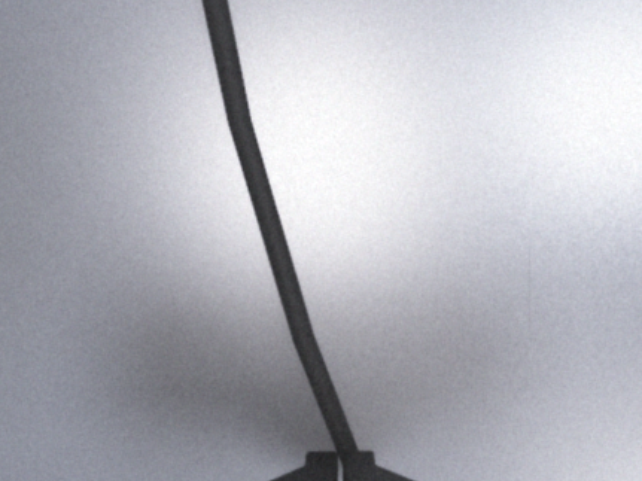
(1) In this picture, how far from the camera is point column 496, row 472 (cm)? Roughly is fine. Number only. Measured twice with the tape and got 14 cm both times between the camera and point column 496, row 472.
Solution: 14
